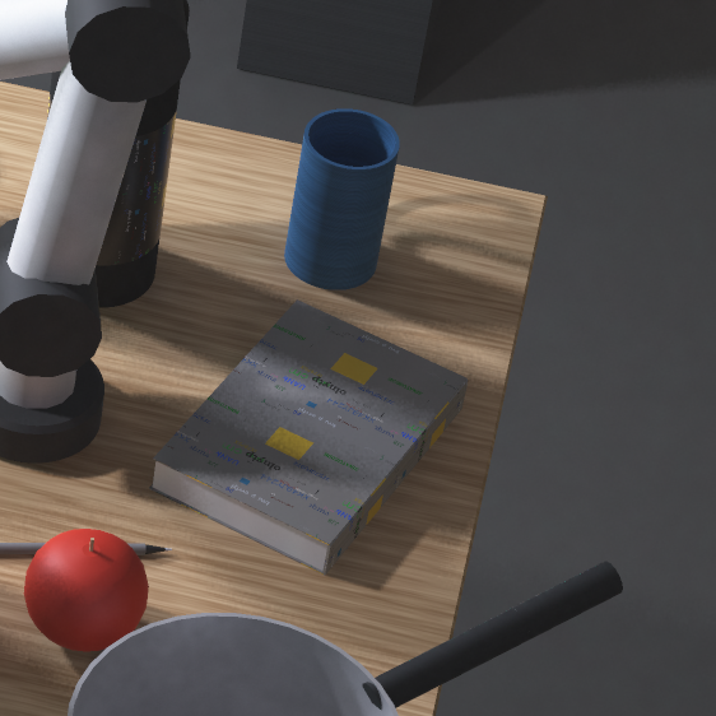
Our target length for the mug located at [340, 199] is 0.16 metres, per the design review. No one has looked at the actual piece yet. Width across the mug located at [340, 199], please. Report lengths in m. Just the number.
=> 0.07
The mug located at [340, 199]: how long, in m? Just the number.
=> 0.13
